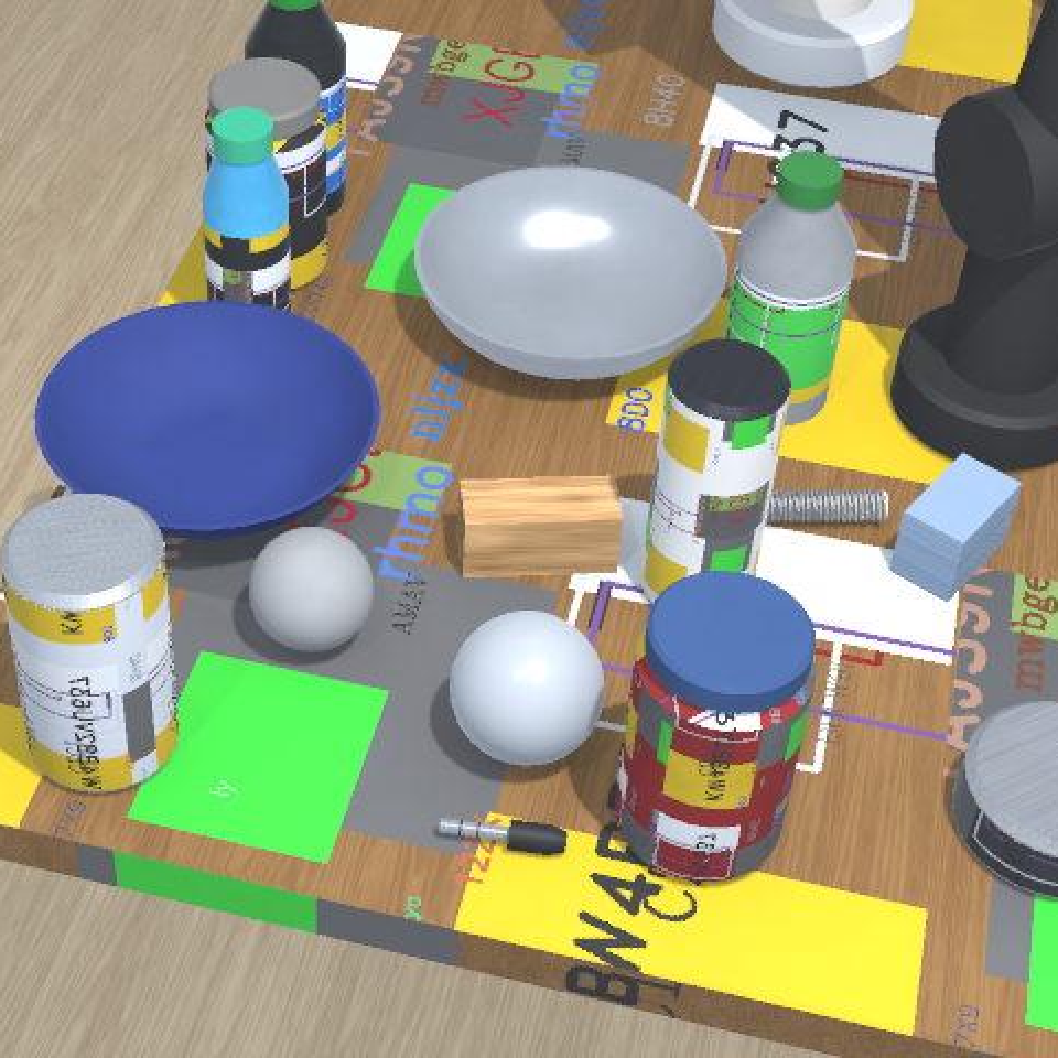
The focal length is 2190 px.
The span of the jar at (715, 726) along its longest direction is 5.2 in.
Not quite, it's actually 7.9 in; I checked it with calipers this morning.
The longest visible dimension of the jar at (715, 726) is 7.9 in.
